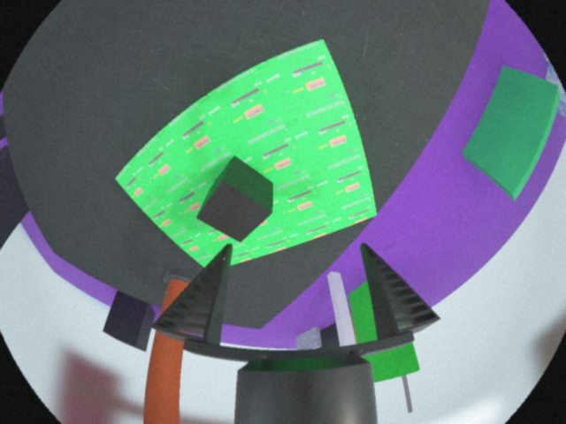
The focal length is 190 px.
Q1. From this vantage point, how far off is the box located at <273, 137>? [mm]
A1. 152

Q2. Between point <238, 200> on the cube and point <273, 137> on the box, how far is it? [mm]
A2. 62

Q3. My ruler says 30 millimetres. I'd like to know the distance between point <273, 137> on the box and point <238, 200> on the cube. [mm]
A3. 30

